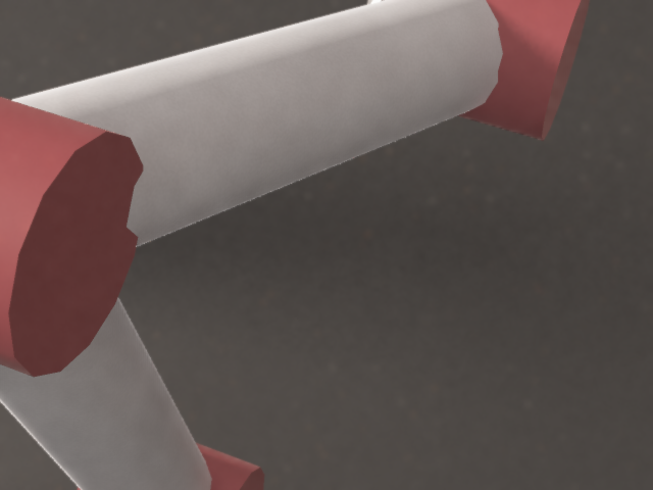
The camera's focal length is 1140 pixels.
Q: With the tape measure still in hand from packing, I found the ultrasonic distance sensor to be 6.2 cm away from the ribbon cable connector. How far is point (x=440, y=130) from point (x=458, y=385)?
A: 17.9 cm
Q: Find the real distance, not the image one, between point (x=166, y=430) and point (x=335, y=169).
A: 34.8 cm
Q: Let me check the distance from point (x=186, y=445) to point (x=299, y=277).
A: 25.8 cm
